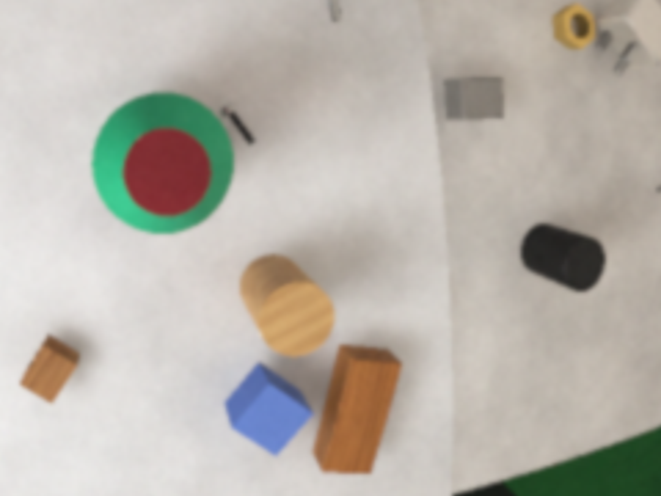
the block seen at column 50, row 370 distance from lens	32.4 cm
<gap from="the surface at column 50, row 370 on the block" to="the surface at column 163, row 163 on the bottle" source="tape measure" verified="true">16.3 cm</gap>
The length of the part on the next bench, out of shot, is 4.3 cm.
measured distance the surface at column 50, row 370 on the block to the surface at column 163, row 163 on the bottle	16.3 cm
